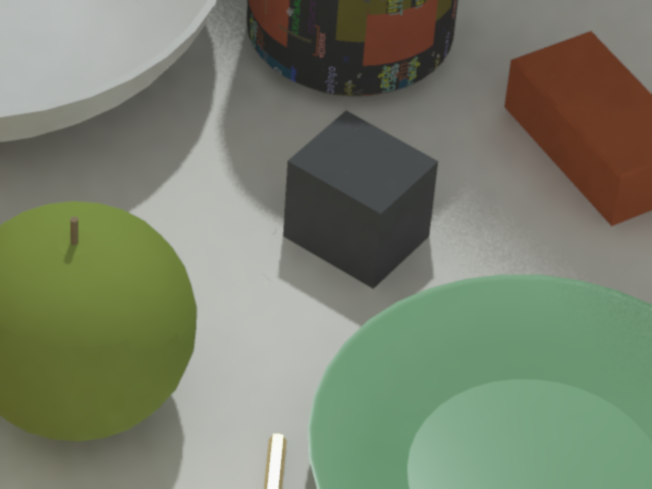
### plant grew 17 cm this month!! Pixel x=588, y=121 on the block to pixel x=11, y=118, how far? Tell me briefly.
Just about 20.4 cm.

